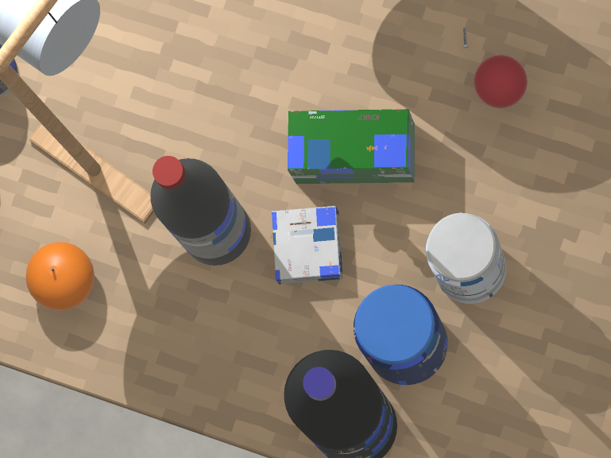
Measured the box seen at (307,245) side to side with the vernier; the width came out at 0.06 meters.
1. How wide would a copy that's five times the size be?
0.3 meters
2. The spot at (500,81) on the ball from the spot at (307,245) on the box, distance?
0.23 meters
